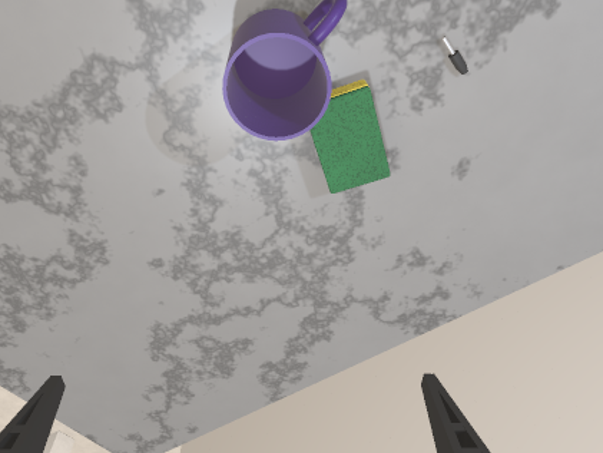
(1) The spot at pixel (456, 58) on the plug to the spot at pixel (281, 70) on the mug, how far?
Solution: Straight line: 15.2 cm.
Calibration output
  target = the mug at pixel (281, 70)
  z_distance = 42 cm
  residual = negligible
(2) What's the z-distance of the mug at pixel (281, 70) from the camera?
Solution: It's 42 cm, as stated.
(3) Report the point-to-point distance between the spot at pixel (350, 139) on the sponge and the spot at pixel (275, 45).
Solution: 10.7 cm
